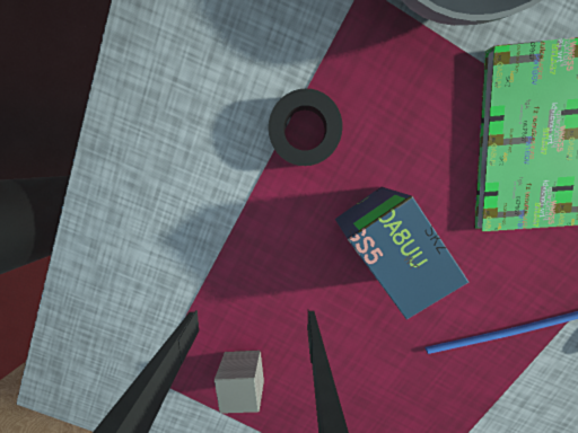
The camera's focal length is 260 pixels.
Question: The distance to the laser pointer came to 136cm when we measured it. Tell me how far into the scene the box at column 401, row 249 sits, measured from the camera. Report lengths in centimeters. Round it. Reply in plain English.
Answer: Measured from the camera, the box at column 401, row 249 is 17cm away.

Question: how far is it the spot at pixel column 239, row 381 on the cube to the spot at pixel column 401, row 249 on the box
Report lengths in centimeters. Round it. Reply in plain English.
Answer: In the real scene, the spot at pixel column 239, row 381 on the cube and the spot at pixel column 401, row 249 on the box are separated by 17cm, point to point.

